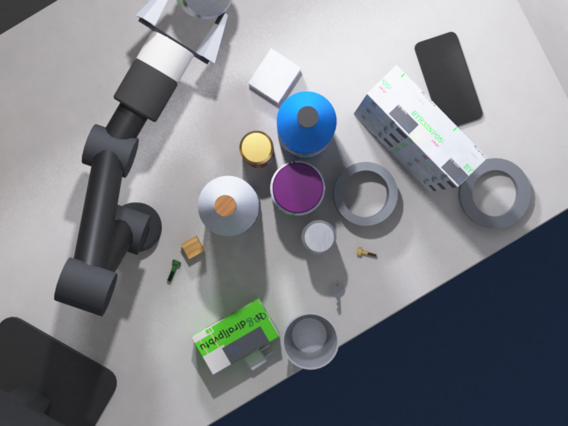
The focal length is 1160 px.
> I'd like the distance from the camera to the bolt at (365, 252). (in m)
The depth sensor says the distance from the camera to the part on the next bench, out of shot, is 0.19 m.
Depth: 1.92 m.
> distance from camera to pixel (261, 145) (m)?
Its depth is about 1.79 m.
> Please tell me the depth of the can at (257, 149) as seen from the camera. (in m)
Roughly 1.79 m.
